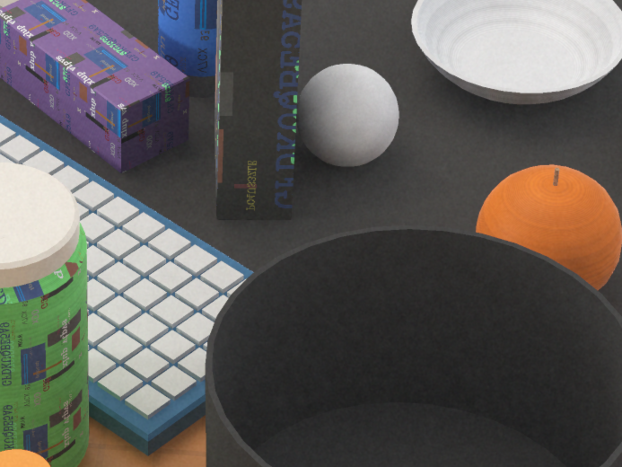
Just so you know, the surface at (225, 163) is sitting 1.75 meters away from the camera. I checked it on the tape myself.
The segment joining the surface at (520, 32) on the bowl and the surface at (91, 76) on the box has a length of 0.3 meters.
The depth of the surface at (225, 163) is 1.75 meters.
